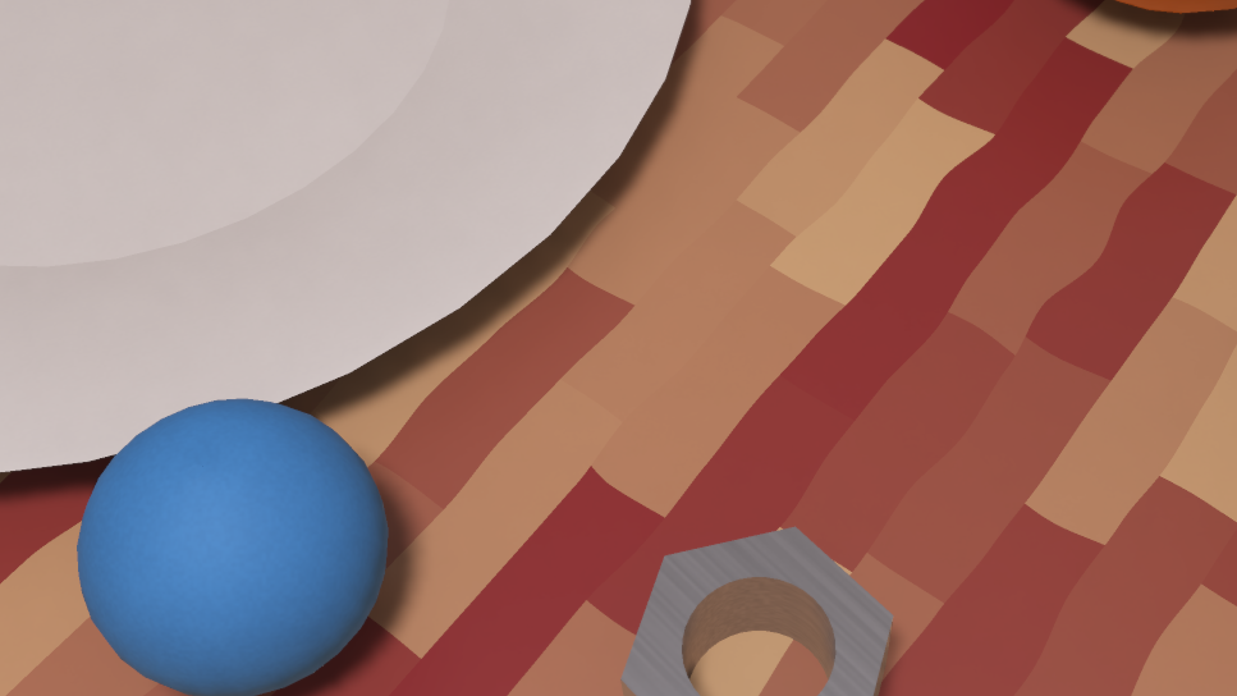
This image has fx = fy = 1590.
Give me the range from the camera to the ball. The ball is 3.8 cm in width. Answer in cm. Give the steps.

Real size ≈ 3.8 cm (your figure)
Opposite edges: (91, 618), (371, 478)
Size in the image = √((371 − 91)² + (618 − 478)²) = 313 px
Distance = focal length × real size / size in the image = 1590 × 3.8 / 313 = 19.3 cm
